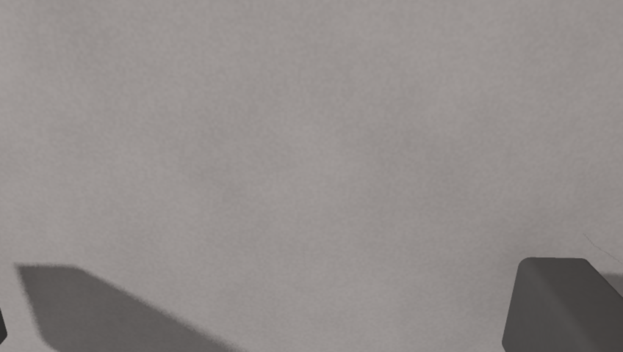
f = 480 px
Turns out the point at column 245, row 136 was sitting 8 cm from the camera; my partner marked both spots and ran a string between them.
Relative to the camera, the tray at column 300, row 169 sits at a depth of 8 cm.
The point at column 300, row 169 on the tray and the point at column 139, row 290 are 4 cm apart.
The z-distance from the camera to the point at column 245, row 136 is 8 cm.
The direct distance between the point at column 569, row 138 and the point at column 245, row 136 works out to 5 cm.
